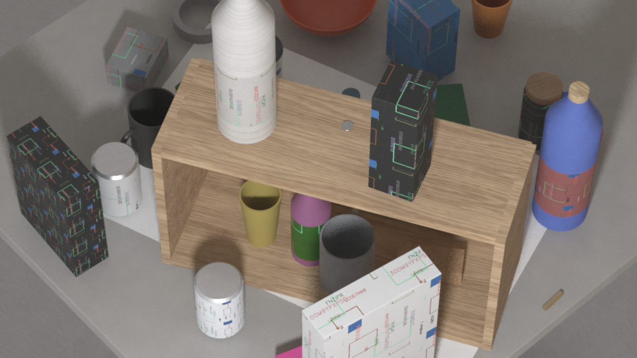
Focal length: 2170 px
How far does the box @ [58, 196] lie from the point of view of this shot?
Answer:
Depth: 10.6 feet.
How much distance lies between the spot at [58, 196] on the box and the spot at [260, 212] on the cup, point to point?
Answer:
Around 1 foot.
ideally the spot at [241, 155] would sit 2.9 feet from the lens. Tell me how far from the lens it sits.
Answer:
The depth is 10.3 feet.
